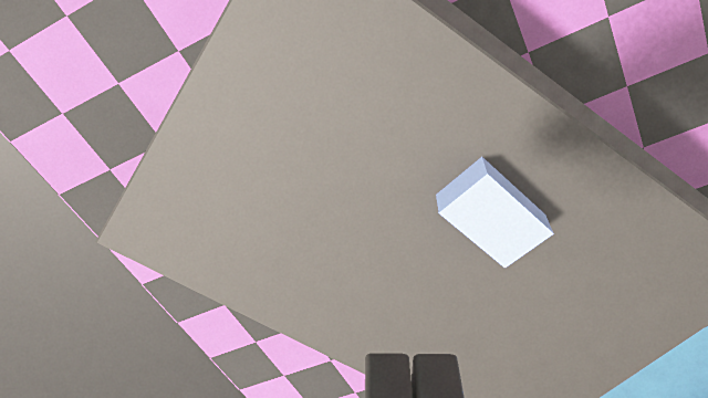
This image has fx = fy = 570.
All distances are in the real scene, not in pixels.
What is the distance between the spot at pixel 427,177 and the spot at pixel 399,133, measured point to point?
0.8 inches
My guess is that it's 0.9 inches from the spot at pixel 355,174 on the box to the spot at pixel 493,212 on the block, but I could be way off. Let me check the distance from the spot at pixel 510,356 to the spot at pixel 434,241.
2.8 inches
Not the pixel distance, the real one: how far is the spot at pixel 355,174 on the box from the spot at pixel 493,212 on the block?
1.9 inches
